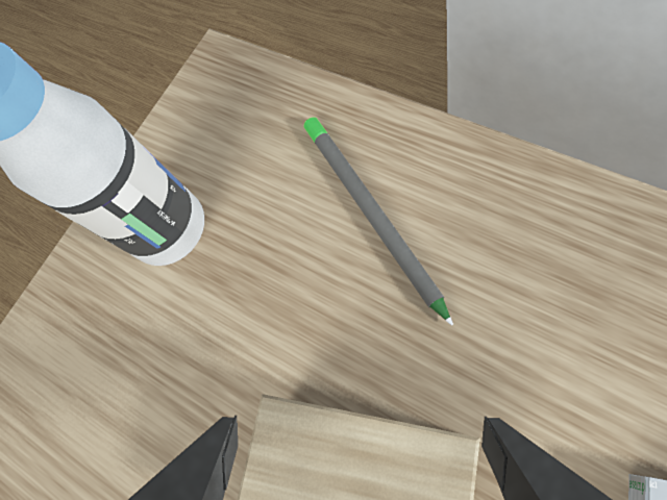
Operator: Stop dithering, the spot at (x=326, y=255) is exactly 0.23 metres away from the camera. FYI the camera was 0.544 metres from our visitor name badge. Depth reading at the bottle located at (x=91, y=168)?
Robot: 0.175 metres.
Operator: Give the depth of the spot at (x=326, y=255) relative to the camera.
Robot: 0.23 metres.
